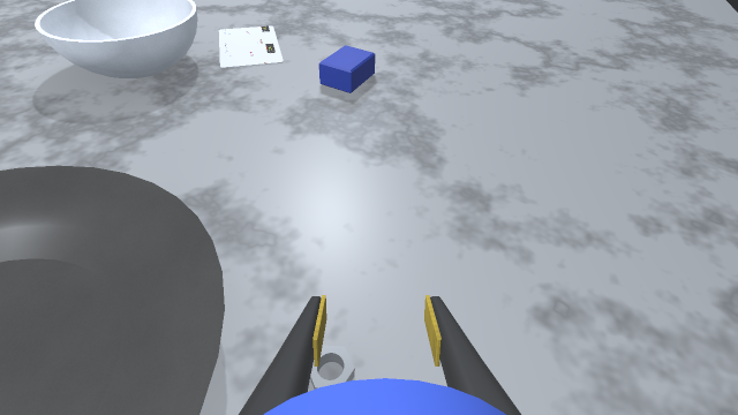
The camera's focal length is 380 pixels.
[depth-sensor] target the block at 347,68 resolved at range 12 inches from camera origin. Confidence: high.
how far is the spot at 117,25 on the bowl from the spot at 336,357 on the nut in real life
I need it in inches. I get 14.6 inches.
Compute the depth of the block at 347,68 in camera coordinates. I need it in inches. 12 inches from the camera.
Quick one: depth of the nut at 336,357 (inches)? 6.2 inches.
